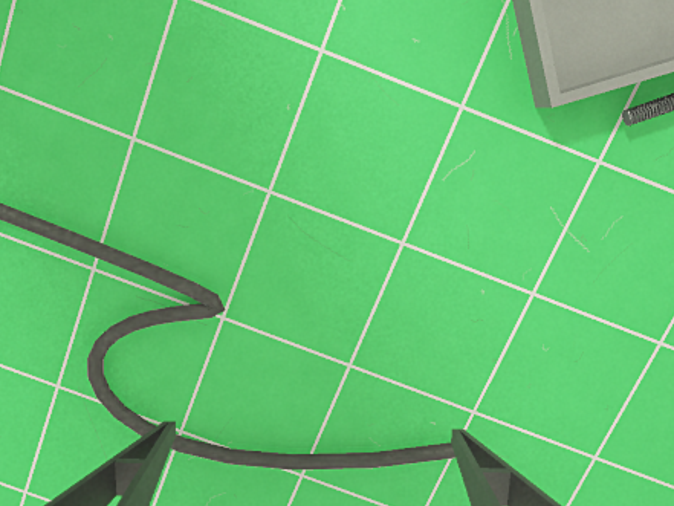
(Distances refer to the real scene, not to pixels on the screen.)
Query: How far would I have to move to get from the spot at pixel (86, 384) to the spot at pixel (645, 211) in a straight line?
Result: 22cm
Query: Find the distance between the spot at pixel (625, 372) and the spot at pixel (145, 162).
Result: 20cm
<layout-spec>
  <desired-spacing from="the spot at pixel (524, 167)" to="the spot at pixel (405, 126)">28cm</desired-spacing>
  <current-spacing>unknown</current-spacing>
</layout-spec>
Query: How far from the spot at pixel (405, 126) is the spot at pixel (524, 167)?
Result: 5cm
